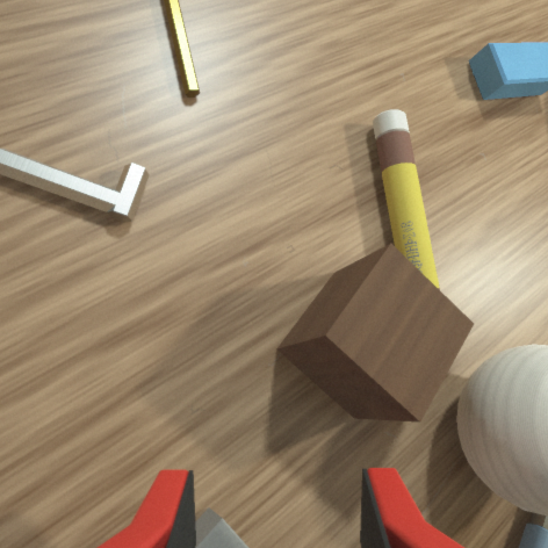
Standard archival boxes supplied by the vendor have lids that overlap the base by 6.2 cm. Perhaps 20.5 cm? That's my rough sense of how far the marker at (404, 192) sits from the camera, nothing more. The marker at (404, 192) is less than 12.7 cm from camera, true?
no
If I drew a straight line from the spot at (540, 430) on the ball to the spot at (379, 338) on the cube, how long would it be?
5.7 cm
